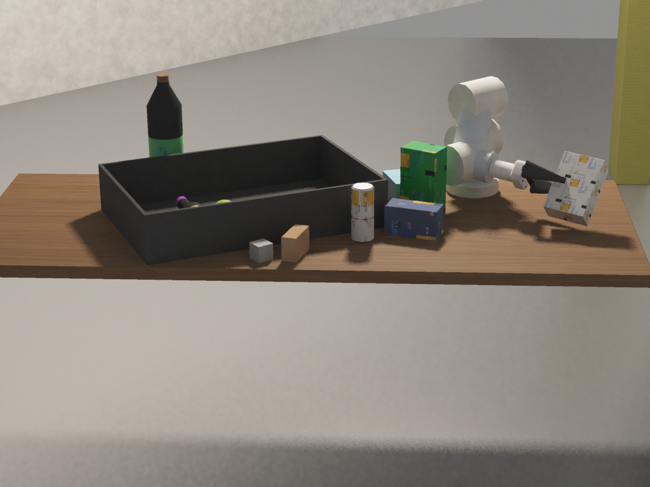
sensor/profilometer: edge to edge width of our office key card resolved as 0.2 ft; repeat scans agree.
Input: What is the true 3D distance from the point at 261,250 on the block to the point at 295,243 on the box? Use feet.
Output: About 0.3 ft, straight-line.
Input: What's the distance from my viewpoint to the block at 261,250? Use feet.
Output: Looks like 10.5 ft.
